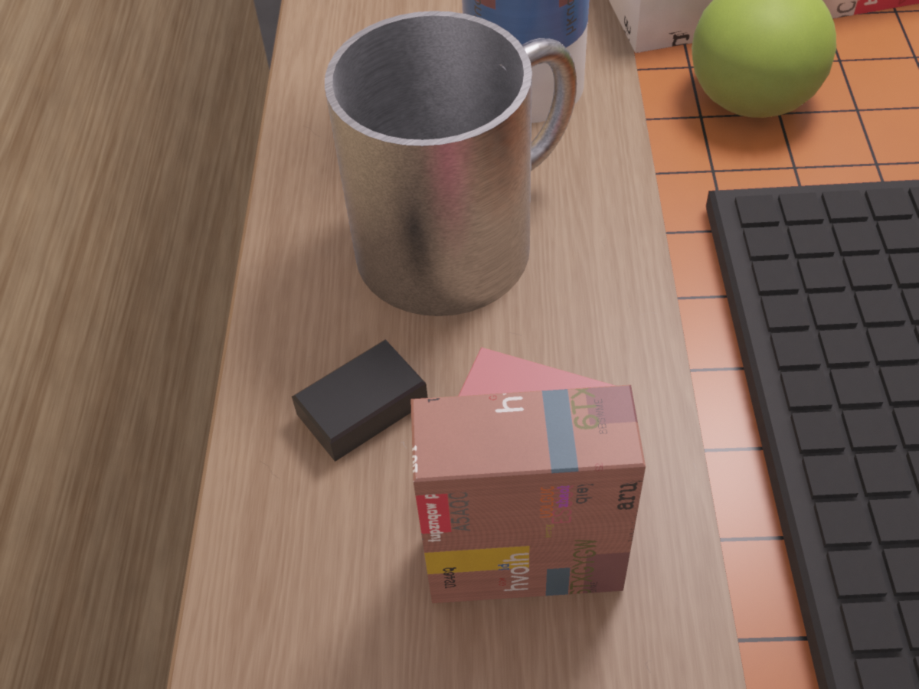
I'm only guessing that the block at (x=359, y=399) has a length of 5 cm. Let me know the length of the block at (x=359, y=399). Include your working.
Distance from the camera ~ 42.4 cm
Edge pixels: (310, 431), (409, 366)
Size in pixels = sqrt((409 - 310)**2 + (431 - 366)**2) = 118 px
Focal length ~ 1080 px
Actual size = distance from the camera * size in pixels / focal length = 42.4 * 118 / 1080 = 4.6 cm
